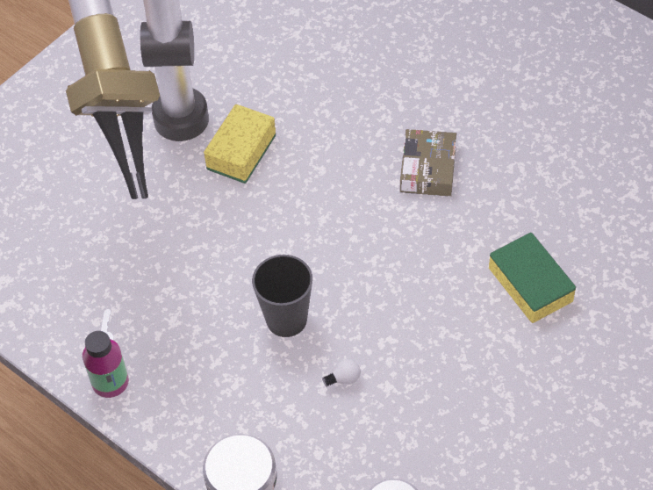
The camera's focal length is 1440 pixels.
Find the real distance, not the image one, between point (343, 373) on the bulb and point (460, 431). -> Roughly 16 cm.
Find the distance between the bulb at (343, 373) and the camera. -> The bulb at (343, 373) sits about 174 cm away.
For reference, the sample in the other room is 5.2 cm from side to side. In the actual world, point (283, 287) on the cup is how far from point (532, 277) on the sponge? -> It comes to 31 cm.
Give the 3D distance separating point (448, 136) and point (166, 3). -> I'd say 42 cm.
